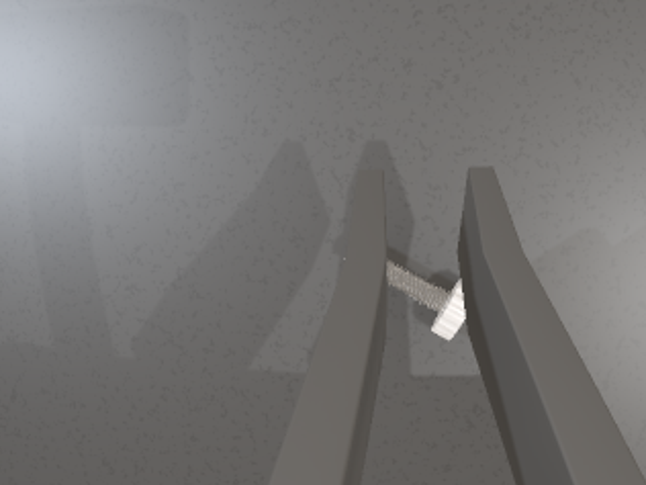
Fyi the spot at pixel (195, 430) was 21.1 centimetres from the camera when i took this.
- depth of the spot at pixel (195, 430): 21.1 centimetres
